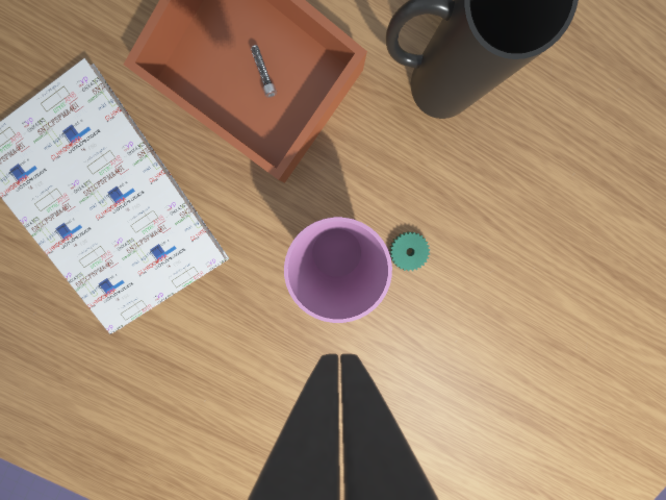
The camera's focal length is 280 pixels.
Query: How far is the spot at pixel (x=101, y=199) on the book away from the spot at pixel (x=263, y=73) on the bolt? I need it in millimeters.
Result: About 206 mm.
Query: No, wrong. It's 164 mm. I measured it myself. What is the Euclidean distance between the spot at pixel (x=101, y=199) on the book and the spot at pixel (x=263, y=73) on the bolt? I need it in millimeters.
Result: 164 mm
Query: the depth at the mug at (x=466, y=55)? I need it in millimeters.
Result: That's 143 mm.
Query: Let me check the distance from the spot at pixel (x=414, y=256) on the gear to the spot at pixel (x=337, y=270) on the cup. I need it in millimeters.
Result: Straight line: 66 mm.
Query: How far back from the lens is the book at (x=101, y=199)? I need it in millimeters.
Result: Depth: 224 mm.
